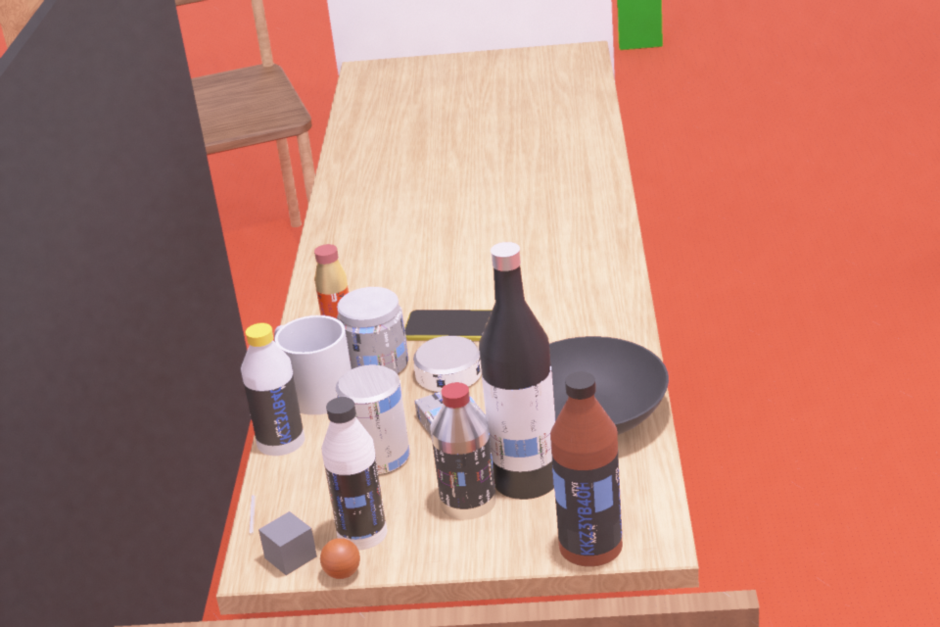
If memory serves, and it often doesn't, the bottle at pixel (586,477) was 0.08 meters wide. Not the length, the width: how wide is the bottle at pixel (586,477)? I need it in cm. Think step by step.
Distance from the camera: about 148.1 cm
Opposite edges: (554, 470), (618, 467)
Size in pixels = sqrt((618 - 554)^2 + (470 - 467)^2) = 64 px
Focal length: about 1460 px
Real size = distance from the camera * size in pixels / focal length = 148.1 * 64 / 1460 = 6.5 cm
